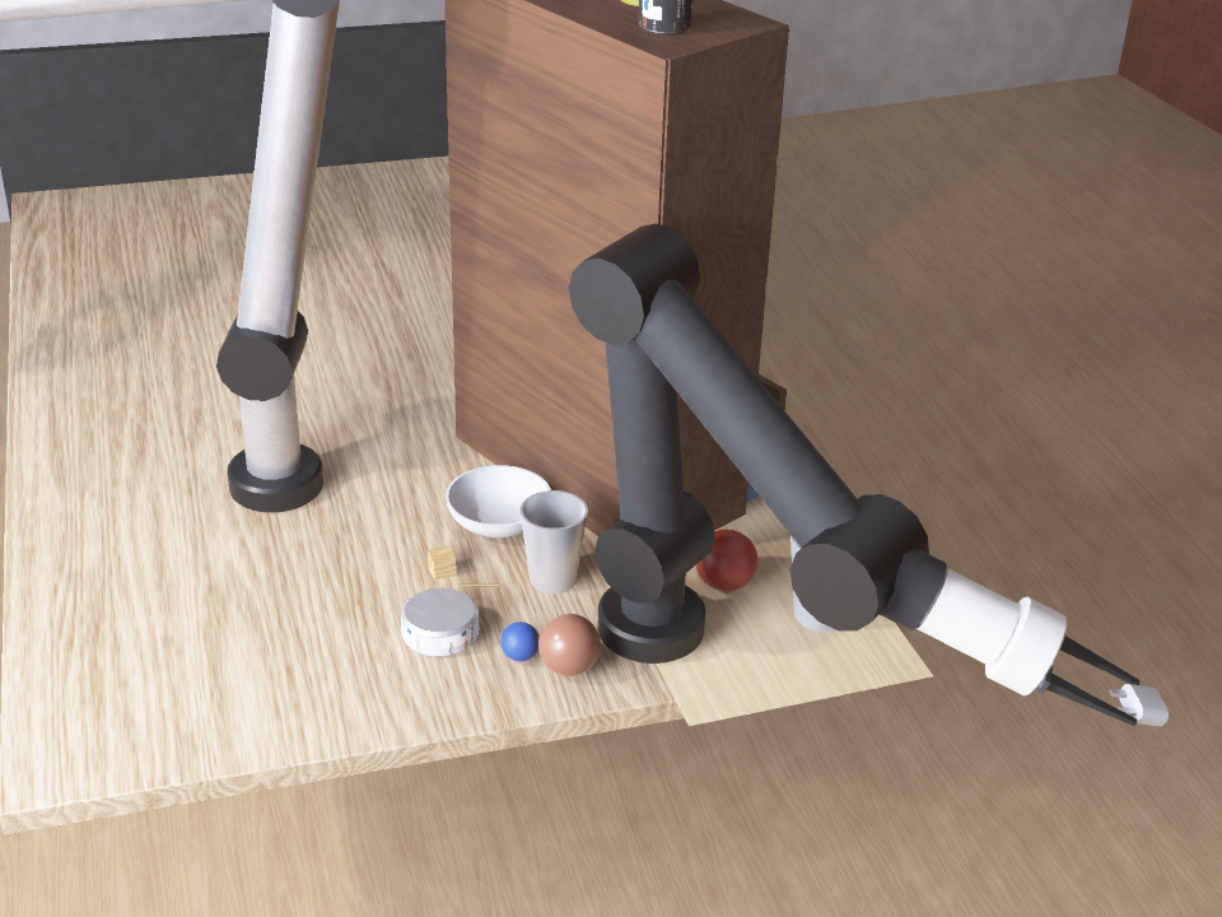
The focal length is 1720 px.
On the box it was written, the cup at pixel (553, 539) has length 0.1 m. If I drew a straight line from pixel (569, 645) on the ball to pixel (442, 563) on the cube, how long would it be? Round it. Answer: 0.2 m
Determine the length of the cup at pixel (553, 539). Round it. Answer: 0.1 m
